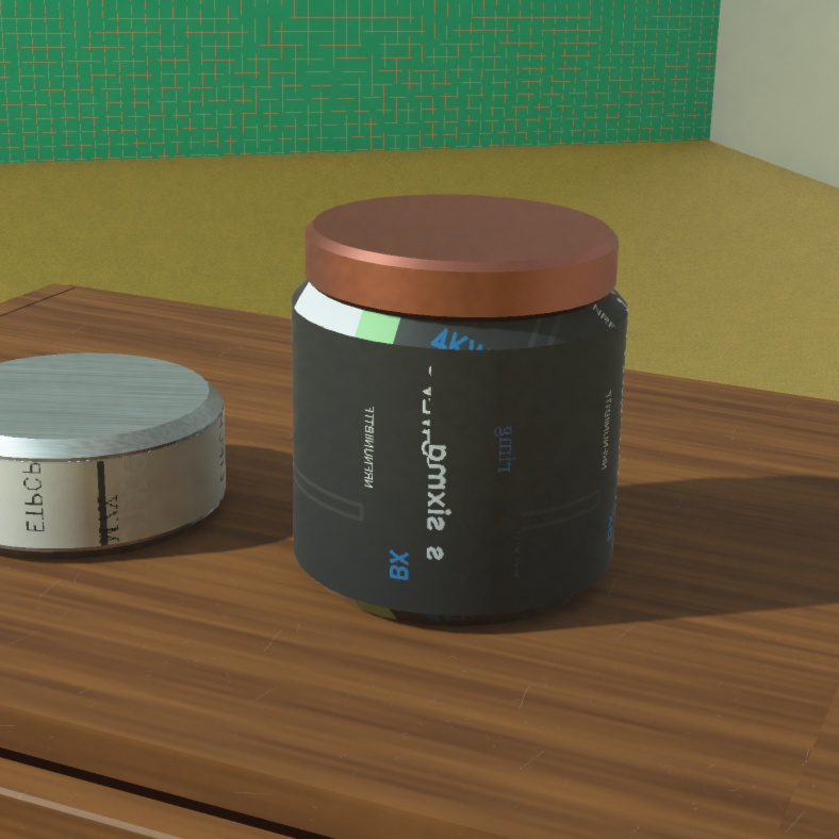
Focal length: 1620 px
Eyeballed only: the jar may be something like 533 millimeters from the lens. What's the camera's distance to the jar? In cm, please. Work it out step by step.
Actual span ~ 8.4 cm
Endpoints: (293, 410), (621, 410)
Span in the image = 621 - 293 = 328 px
Distance from the camera = focal length * actual span / span in the image = 1620 * 8.4 / 328 = 41.5 cm
